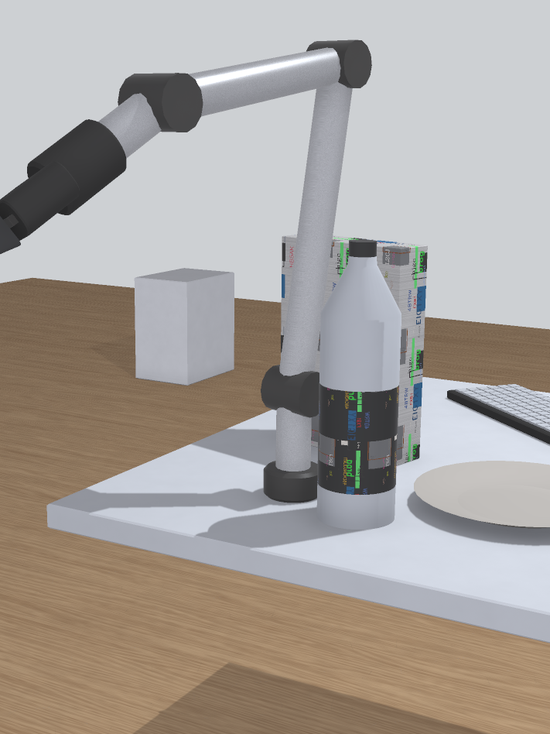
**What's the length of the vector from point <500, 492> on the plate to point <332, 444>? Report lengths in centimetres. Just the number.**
25

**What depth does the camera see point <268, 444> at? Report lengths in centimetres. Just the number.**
162

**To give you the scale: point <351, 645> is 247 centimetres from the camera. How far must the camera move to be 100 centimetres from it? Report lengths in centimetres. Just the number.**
147

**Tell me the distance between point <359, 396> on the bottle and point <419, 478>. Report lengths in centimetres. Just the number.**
20

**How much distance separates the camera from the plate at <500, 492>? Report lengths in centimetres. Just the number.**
141

